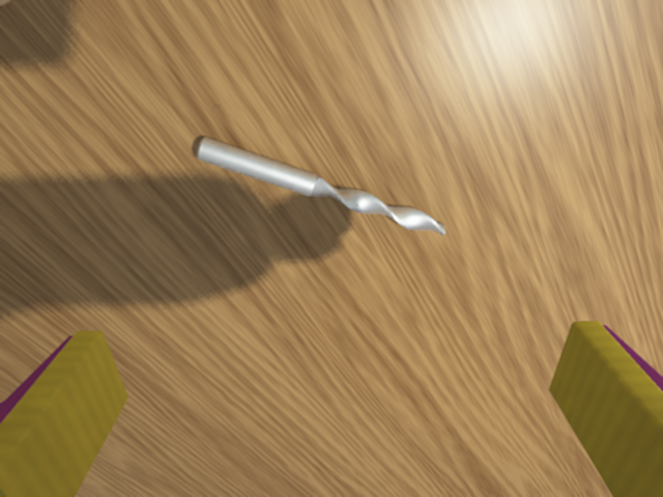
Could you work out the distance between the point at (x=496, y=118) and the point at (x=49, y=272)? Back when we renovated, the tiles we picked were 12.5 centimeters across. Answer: About 22.3 centimeters
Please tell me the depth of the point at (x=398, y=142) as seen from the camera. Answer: About 16.7 centimeters
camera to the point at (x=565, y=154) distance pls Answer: About 16.9 centimeters
